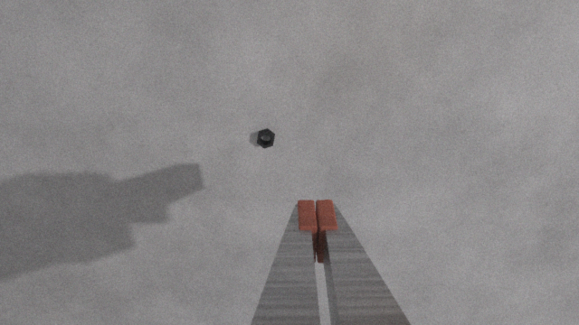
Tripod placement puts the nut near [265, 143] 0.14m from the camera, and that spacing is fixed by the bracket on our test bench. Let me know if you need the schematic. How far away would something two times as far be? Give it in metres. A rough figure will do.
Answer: That would be 0.28m.
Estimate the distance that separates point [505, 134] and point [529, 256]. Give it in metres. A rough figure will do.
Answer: 0.09m
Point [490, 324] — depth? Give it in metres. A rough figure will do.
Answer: 0.22m from the camera.
